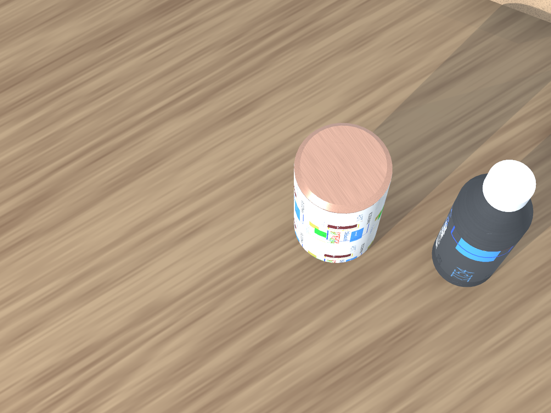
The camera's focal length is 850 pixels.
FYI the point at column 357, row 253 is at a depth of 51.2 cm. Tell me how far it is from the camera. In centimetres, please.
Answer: 51.2 cm
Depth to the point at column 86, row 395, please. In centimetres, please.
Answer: 49.9 cm
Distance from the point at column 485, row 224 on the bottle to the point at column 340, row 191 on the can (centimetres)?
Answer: 7.5 cm
